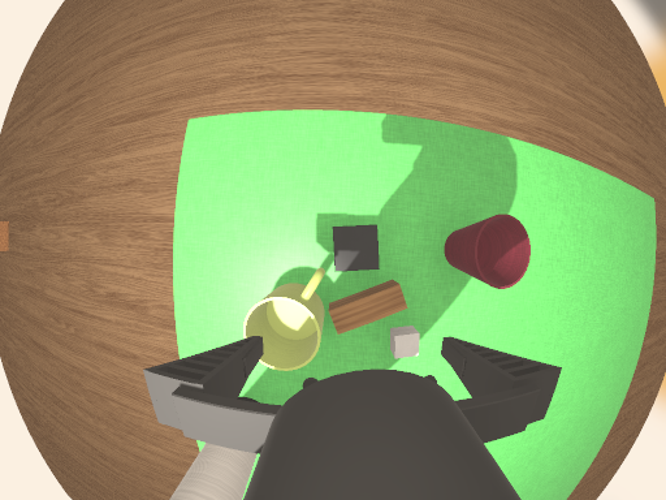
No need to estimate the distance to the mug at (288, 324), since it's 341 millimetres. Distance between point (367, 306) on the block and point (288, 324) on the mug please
~115 millimetres
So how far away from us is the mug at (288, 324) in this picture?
341 millimetres
